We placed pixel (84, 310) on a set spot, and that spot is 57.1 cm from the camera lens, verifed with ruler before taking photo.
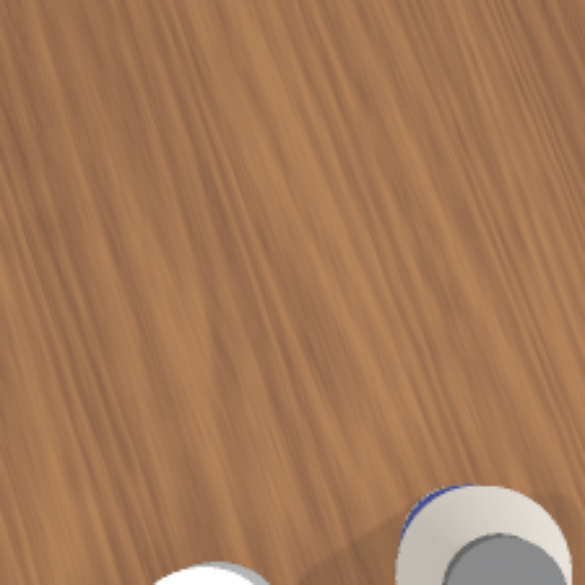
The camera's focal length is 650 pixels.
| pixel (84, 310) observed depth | 57.1 cm |
